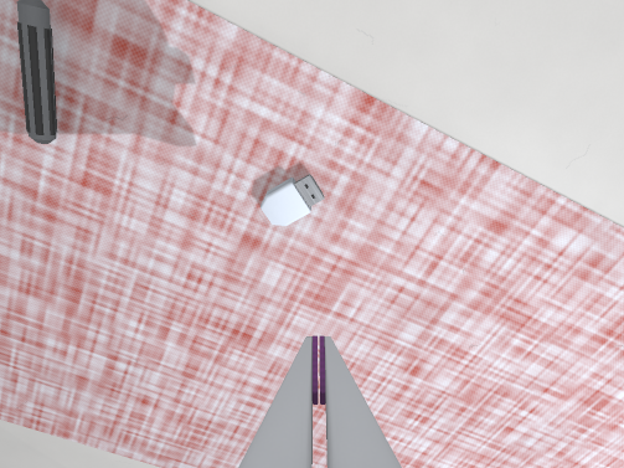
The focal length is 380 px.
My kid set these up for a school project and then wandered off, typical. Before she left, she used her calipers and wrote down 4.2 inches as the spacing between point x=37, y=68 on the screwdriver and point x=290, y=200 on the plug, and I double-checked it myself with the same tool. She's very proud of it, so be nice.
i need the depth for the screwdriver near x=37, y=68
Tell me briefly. Depth: 5.6 inches.
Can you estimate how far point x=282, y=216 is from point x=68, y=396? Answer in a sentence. It comes to 7.2 inches.
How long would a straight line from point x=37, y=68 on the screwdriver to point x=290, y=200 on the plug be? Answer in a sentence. It comes to 4.2 inches.
